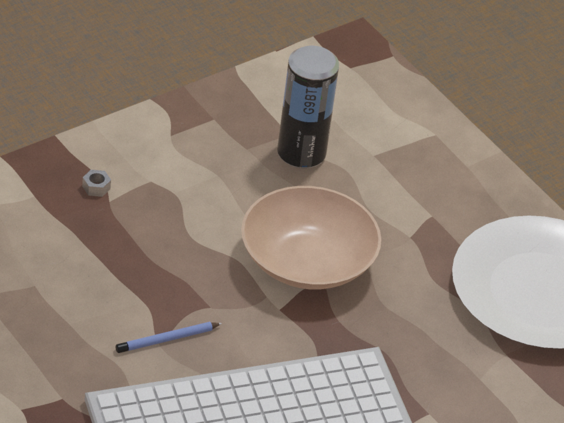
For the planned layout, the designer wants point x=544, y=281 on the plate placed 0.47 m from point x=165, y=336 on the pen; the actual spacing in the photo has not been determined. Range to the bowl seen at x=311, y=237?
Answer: approx. 2.82 m
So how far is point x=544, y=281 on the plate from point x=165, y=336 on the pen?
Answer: approx. 0.41 m
